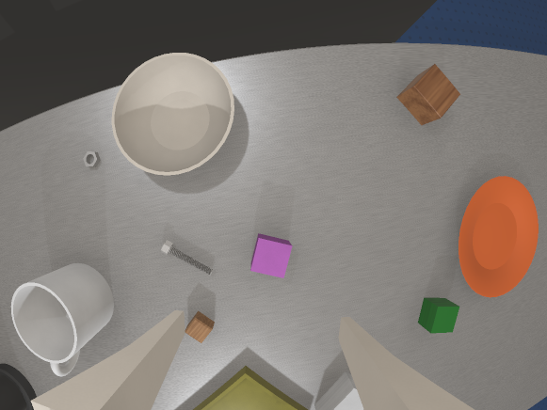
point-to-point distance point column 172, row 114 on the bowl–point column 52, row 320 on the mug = 10.6 in
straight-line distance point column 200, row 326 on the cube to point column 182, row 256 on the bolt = 2.9 in
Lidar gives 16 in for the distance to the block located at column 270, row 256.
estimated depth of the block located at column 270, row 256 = 16 in
